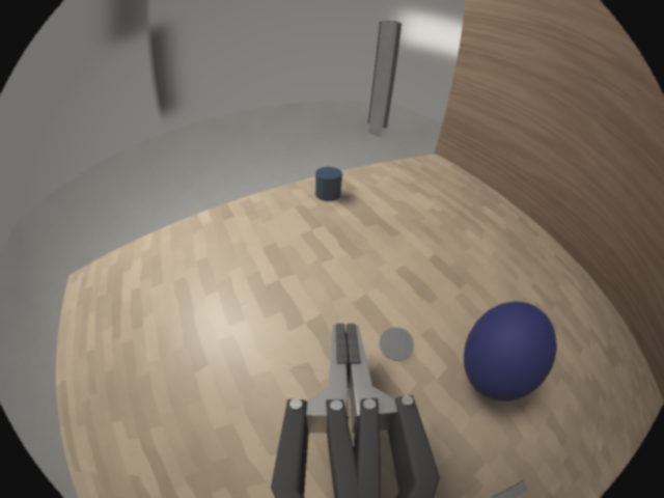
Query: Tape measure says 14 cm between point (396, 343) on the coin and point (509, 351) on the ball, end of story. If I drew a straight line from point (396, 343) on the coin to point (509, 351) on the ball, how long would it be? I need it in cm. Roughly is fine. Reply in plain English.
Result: Point (396, 343) on the coin and point (509, 351) on the ball are 14 cm apart.
